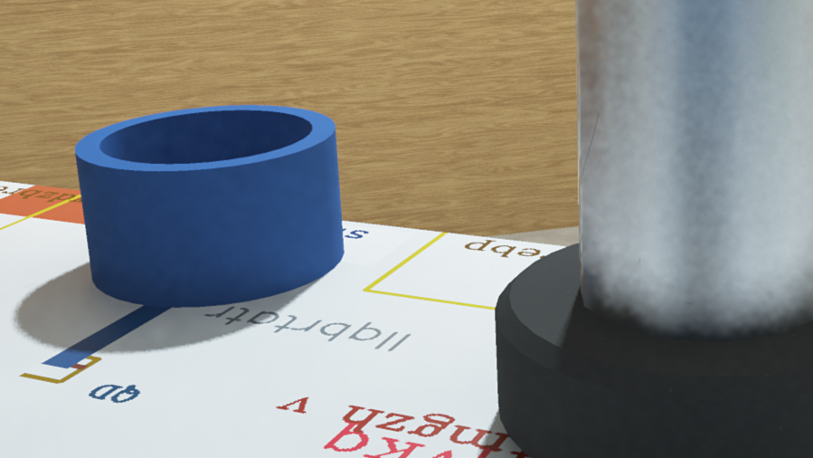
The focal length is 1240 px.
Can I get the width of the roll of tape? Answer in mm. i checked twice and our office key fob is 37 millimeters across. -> 89 millimeters.
